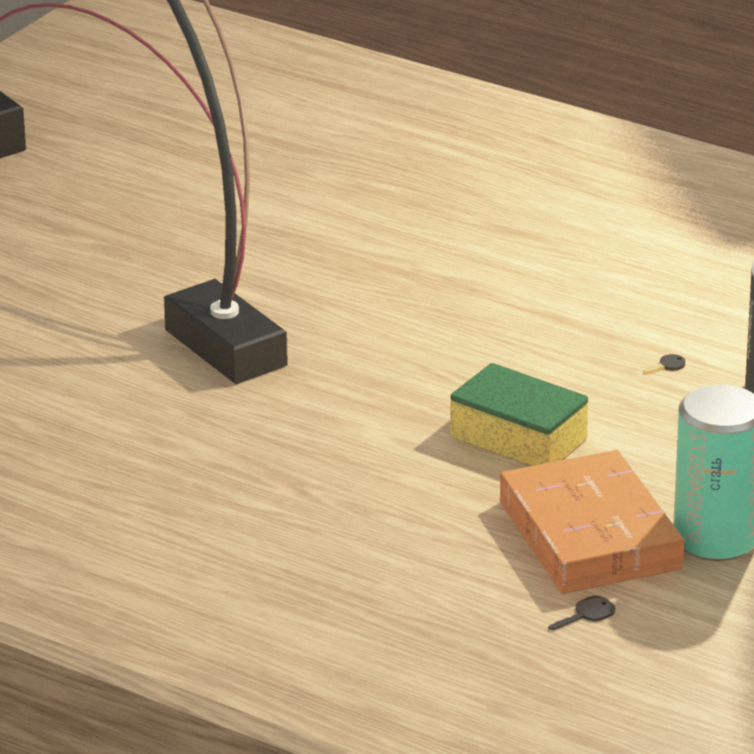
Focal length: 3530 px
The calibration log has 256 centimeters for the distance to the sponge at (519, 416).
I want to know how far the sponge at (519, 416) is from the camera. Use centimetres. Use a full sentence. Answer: The camera is separated from the sponge at (519, 416) by 256 centimeters.
